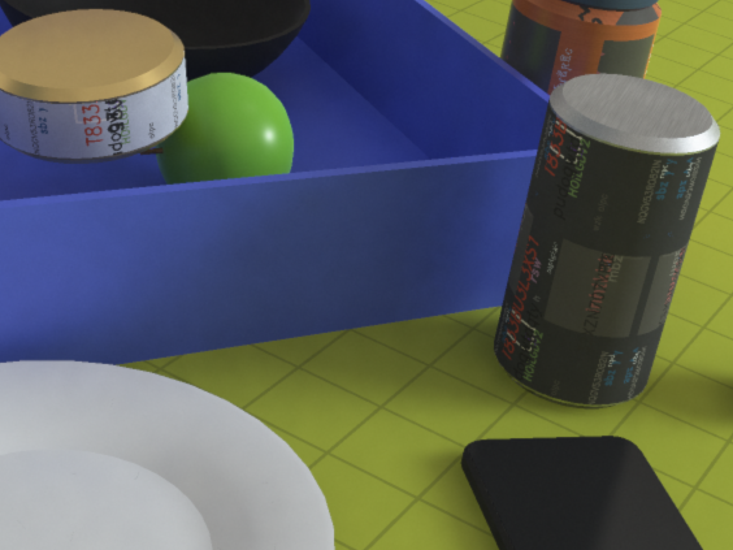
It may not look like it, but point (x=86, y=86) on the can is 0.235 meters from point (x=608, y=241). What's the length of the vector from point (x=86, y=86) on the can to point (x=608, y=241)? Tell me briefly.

0.235 meters

